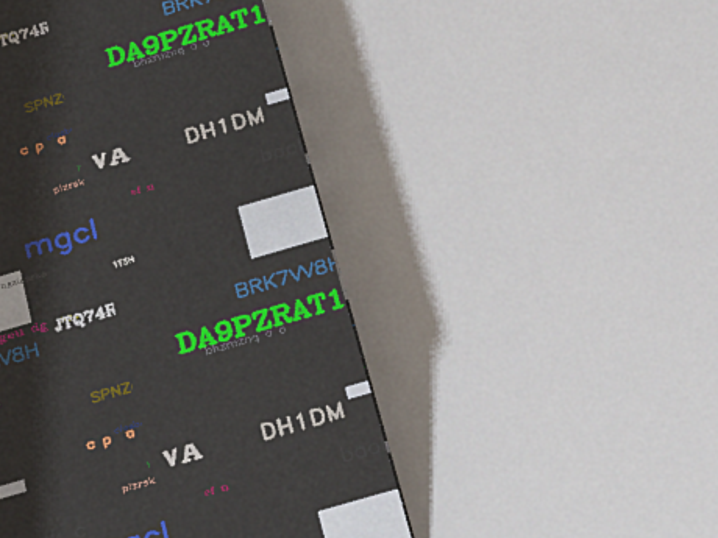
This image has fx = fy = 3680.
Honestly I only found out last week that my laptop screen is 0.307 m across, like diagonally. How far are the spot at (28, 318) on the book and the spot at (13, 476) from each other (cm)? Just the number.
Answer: 3.6
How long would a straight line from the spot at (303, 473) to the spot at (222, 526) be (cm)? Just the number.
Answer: 1.9
